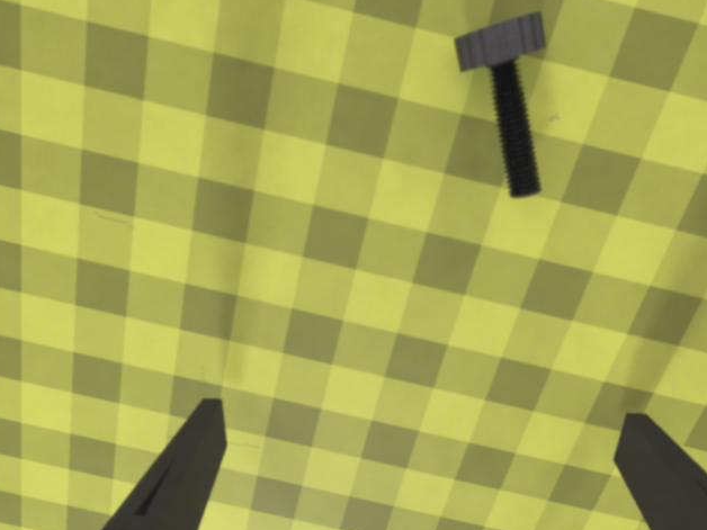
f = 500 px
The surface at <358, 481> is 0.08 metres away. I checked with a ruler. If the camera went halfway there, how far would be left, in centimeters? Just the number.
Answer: 4
